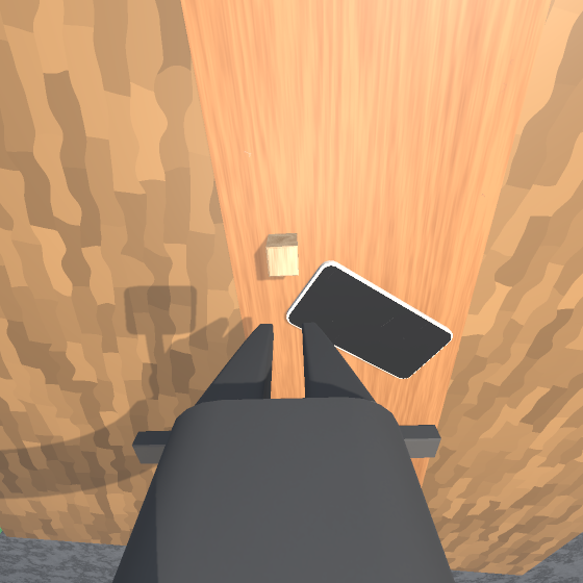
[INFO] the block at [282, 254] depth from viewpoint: 23.3 cm
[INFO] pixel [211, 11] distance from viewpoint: 18.7 cm
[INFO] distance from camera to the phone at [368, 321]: 29.4 cm
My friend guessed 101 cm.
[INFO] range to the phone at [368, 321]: 29.4 cm
